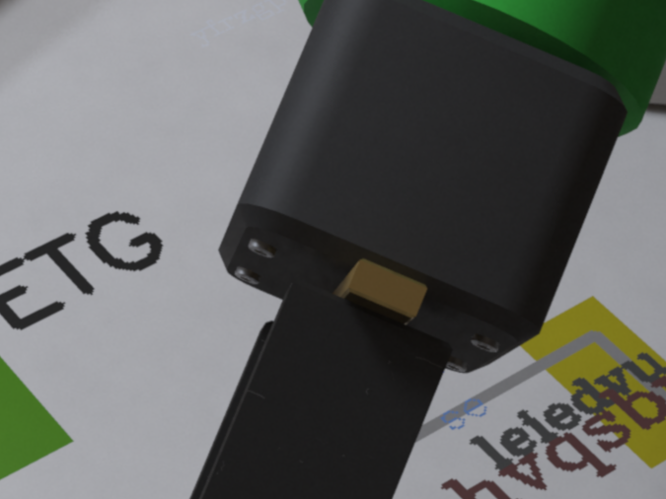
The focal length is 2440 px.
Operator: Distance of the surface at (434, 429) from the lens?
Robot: Approximately 623 millimetres.
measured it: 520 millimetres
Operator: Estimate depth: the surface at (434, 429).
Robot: 520 millimetres.
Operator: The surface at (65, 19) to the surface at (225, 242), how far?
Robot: Approximately 242 millimetres.
